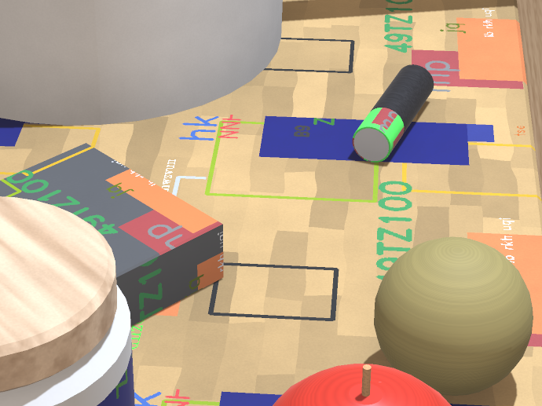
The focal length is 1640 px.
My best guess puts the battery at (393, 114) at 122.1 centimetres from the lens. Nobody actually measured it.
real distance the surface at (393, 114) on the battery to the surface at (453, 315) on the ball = 19.4 centimetres.
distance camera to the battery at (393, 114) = 74 centimetres.
